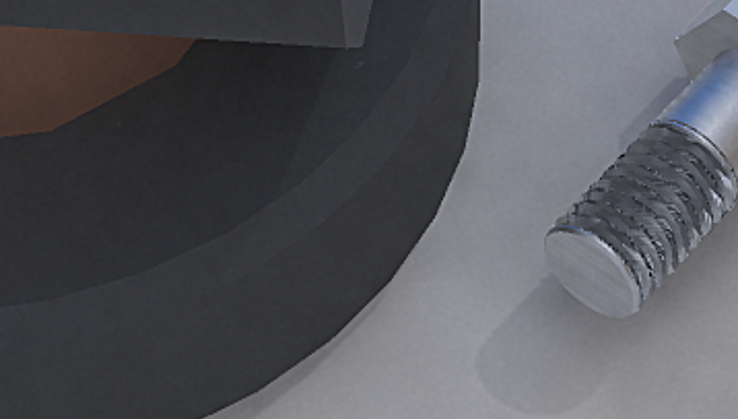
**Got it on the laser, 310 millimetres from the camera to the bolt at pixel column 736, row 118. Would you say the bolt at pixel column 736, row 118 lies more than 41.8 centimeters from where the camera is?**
no

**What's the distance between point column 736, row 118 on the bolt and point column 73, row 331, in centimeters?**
roughly 7.7 centimeters

